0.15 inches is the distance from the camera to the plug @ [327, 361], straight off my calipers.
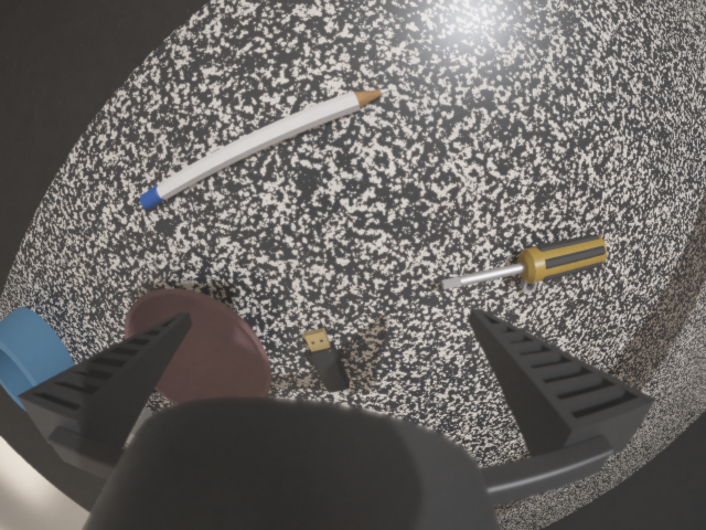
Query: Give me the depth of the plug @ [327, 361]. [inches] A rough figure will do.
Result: About 7 inches, going by the photo. Is 0.15 inches a typo?
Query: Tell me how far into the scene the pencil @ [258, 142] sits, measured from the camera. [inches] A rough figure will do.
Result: About 5 inches.
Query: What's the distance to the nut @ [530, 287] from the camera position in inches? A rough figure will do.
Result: About 7 inches.
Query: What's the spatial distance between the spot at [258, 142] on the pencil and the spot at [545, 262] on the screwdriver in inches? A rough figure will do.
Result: About 6 inches.
